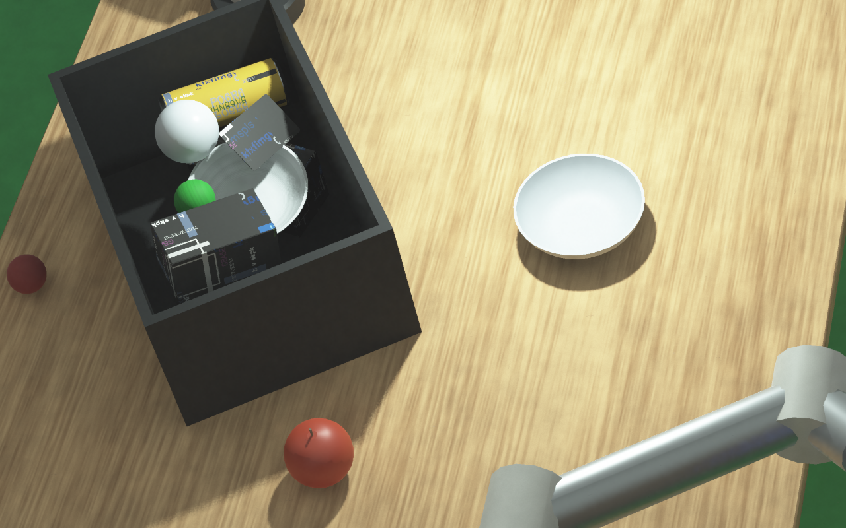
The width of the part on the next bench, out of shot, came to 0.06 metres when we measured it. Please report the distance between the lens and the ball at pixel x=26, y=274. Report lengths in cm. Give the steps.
Real size ~ 4.2 cm
Opposite edges: (12, 288), (40, 260)
Size in pixels = sqrt((40 - 12)**2 + (288 - 260)**2) = 40 px
Focal length ~ 2450 px
Distance = focal length * real size / size in pixels = 2450 * 4.2 / 40 = 257.2 cm
